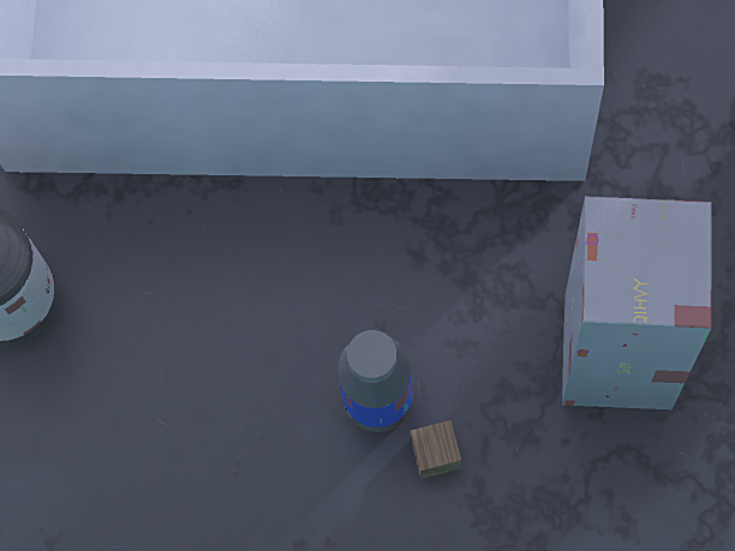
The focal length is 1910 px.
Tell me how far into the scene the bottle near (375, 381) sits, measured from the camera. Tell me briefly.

The depth is 1.17 m.

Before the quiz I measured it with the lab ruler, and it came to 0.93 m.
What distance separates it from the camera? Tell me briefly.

It's 0.93 m.

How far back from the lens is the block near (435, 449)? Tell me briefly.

The depth is 0.98 m.

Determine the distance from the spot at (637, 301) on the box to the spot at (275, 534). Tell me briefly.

0.25 m

